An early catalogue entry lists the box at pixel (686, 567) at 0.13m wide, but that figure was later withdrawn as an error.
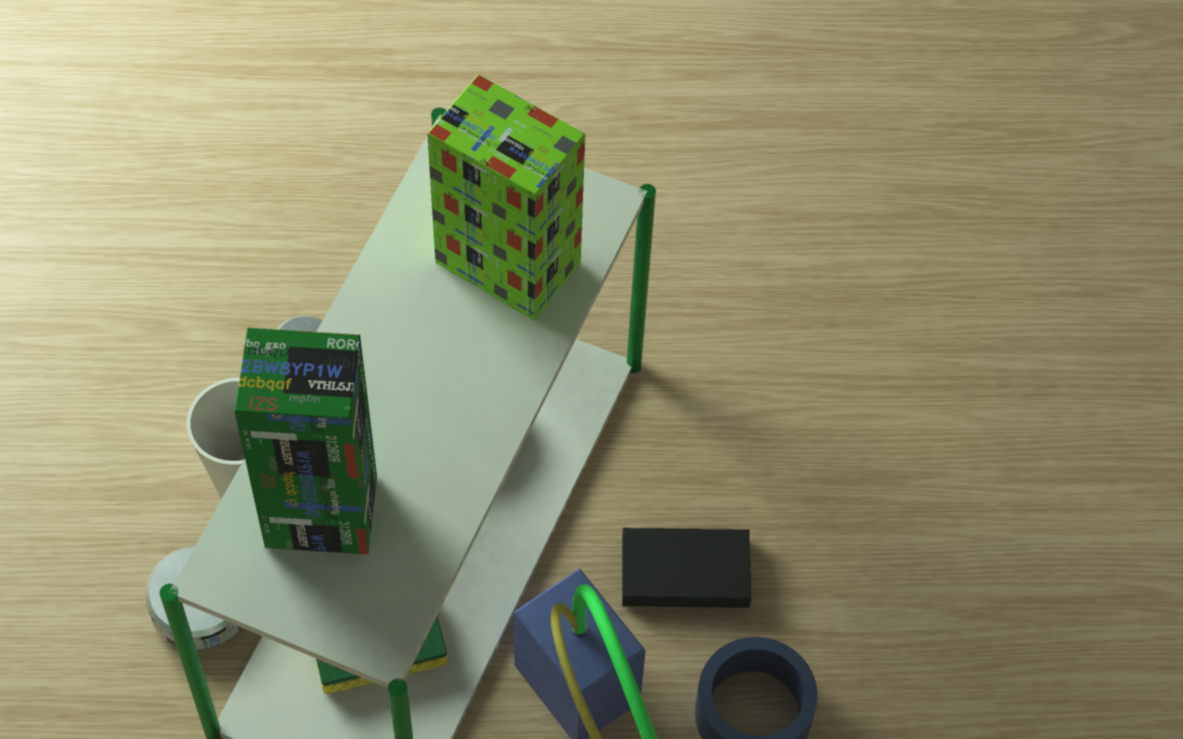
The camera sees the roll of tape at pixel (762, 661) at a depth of 2.02m.
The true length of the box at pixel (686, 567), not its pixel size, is 0.11m.
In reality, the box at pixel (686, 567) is 0.07m wide.
